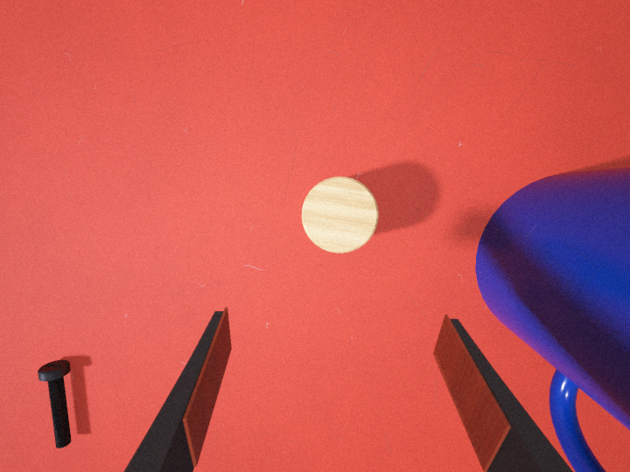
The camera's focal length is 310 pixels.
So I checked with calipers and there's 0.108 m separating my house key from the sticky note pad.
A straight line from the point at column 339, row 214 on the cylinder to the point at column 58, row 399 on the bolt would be 0.21 m long.
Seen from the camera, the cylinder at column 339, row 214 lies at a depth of 0.138 m.
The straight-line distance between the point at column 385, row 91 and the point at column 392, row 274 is 0.096 m.
